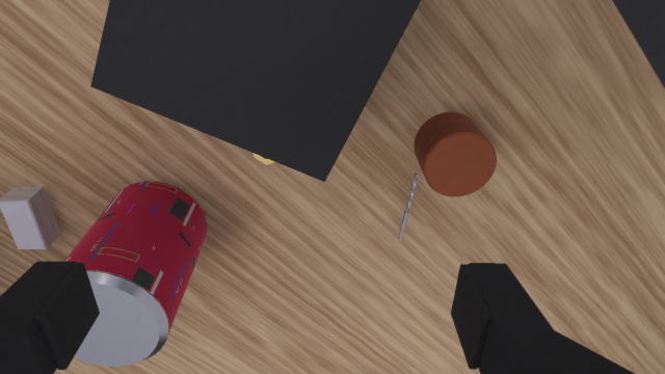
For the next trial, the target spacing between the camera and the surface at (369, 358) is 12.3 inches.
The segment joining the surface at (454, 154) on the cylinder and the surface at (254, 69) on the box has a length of 5.7 inches.
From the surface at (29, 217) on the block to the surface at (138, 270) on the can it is 5.1 inches.
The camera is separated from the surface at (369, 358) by 17.1 inches.
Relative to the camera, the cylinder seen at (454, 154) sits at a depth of 11.3 inches.
